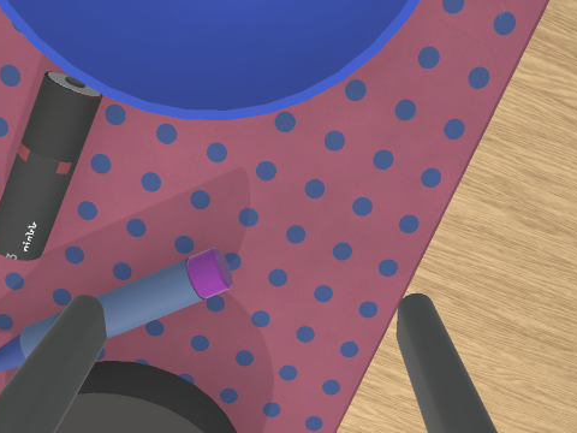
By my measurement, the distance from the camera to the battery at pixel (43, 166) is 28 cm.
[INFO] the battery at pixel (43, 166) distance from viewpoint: 28 cm
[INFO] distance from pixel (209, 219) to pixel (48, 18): 12.9 cm
